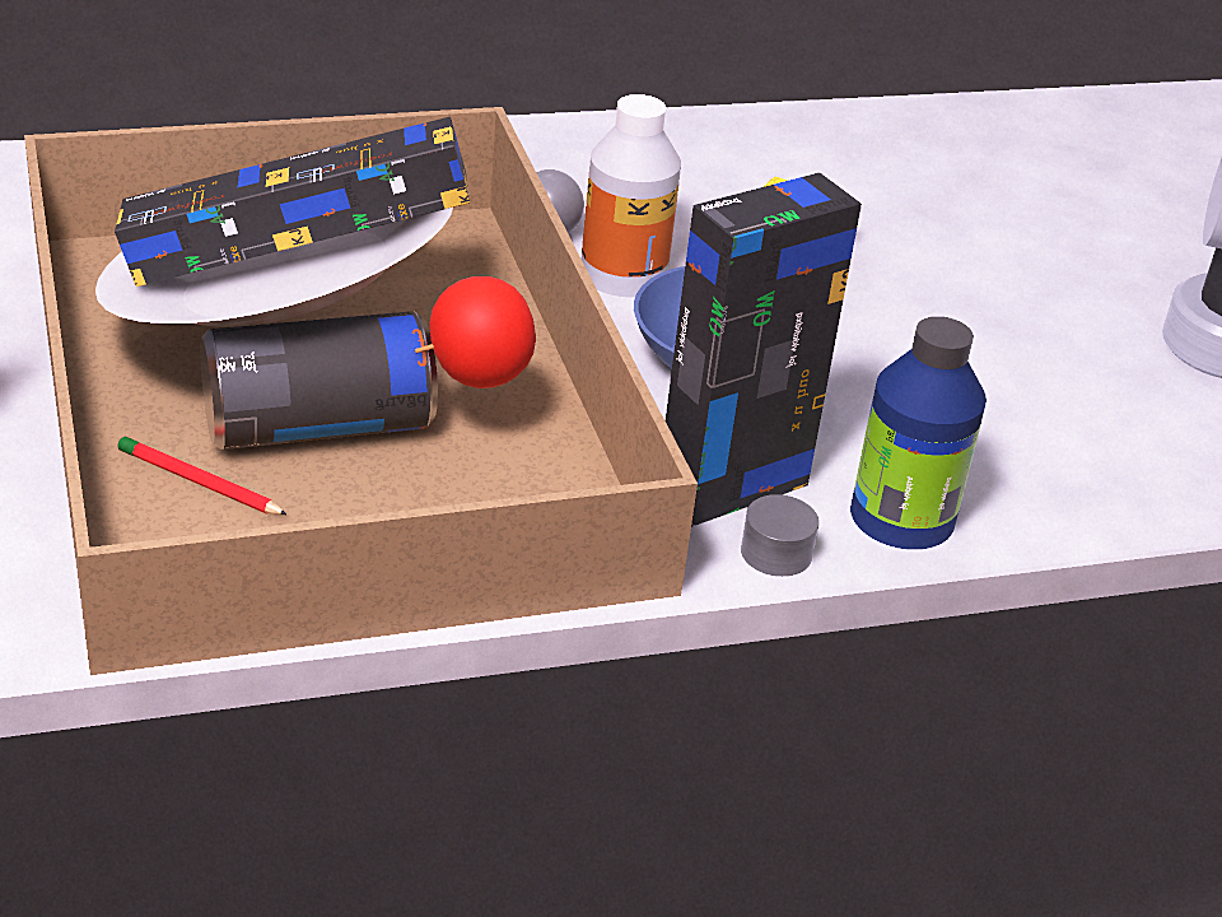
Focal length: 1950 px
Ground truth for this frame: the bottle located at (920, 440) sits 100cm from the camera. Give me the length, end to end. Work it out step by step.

Depth = 100.0 cm (your figure)
Endpoints: (893, 545), (949, 319)
Apparent size = √((949 − 893)² + (545 − 319)²) = 233 px
Actual size = depth × apparent size / focal length = 100.0 × 233 / 1950 = 11.9 cm
